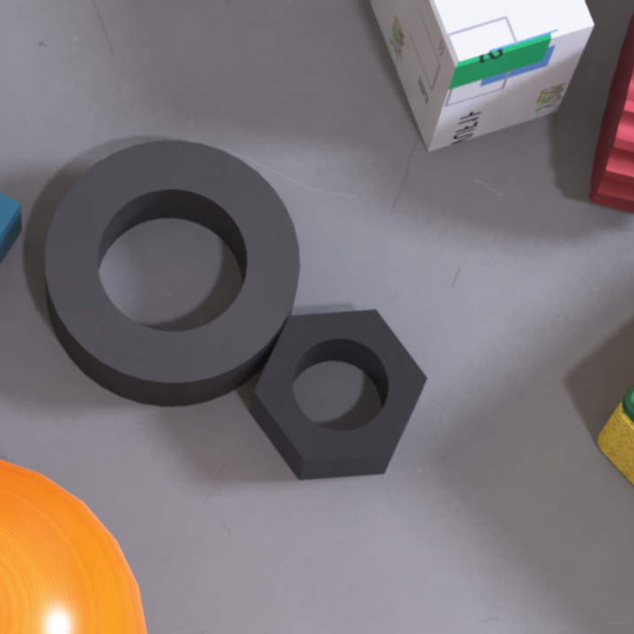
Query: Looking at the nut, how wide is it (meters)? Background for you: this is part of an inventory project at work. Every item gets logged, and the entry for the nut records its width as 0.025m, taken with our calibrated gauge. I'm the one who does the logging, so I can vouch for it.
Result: 0.025m.
